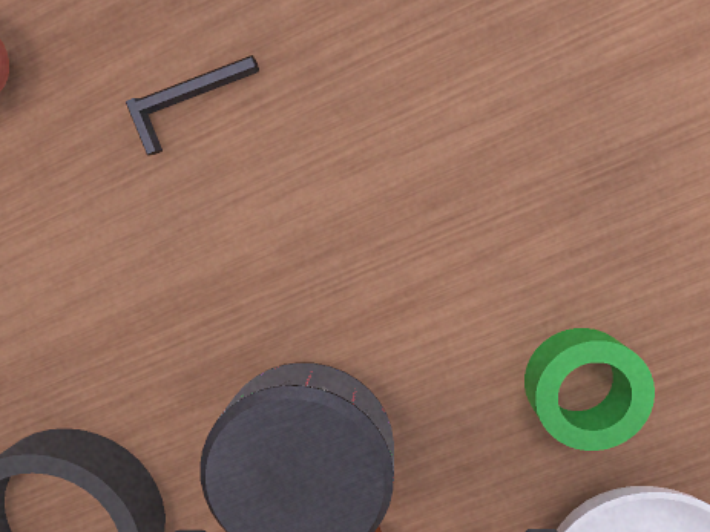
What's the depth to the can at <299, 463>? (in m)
0.207
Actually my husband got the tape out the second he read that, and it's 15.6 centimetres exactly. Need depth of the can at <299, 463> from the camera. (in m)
0.156
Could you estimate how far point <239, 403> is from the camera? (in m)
0.156
